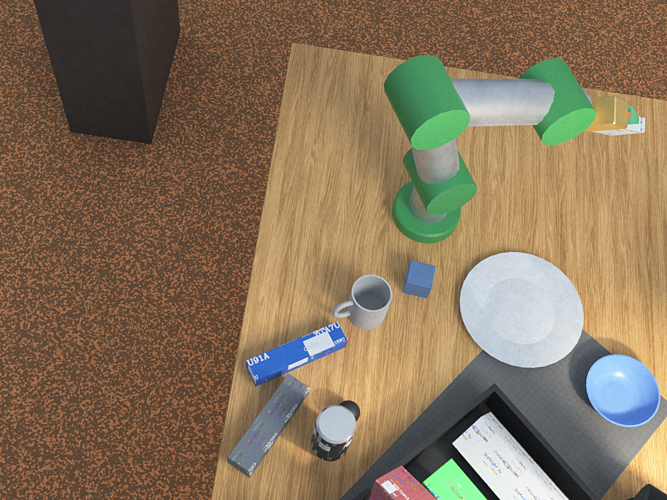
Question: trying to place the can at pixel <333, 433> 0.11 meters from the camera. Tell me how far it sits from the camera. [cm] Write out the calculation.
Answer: Physical size ~ 6.3 cm
Endpoints: (314, 427), (351, 439)
Size in pixels = sqrt((351 - 314)**2 + (439 - 427)**2) = 39 px
Focal length ~ 900 px
Depth = focal length * physical size / size in pixels = 900 * 6.3 / 39 = 145.4 cm
